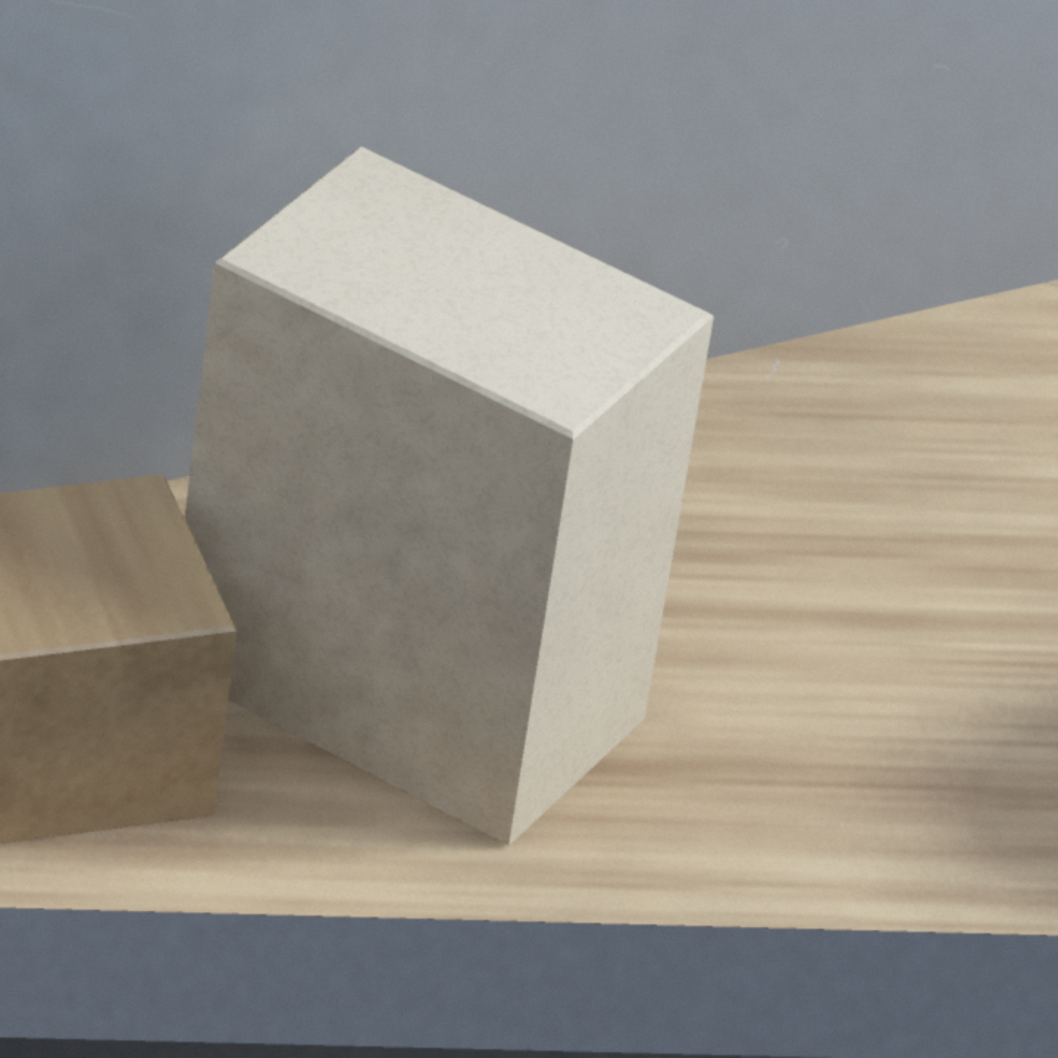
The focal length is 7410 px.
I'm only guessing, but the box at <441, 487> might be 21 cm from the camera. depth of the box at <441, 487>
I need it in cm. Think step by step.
Physical size ≈ 8.7 cm
Edges: (200, 383), (663, 605)
Apparent size = √((663 − 200)² + (605 − 383)²) = 513 px
Depth = focal length × physical size / apparent size = 7410 × 8.7 / 513 = 125.7 cm
